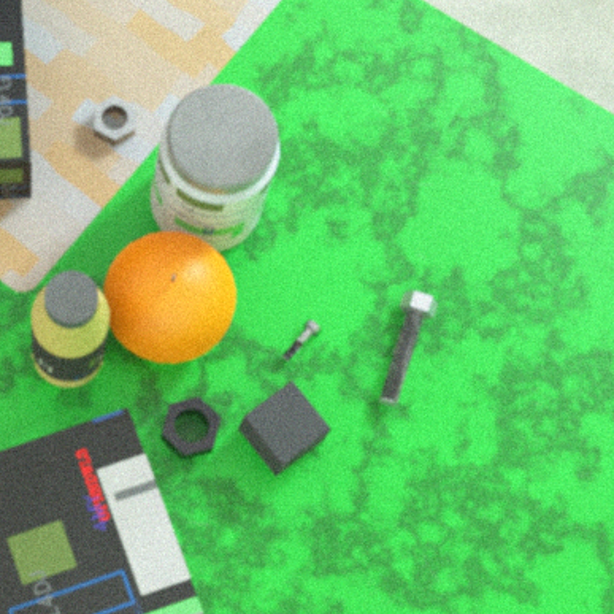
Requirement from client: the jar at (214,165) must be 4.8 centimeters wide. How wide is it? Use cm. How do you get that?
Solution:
Depth ≈ 117.8 cm
Endpoints: (160, 146), (270, 183)
Size in pixels = √((270 − 160)² + (183 − 146)²) = 116 px
Focal length ≈ 2070 px
True size = depth × size in pixels ÷ focal length = 117.8 × 116 ÷ 2070 = 6.6 cm
